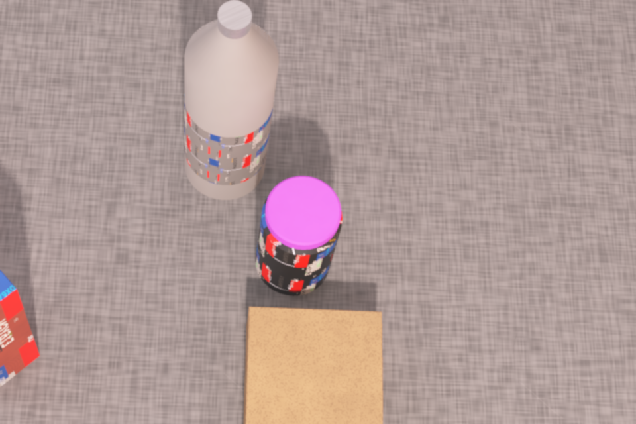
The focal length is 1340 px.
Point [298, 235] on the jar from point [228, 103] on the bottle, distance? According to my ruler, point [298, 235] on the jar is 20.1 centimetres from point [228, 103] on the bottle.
That's given as 20.1 centimetres.
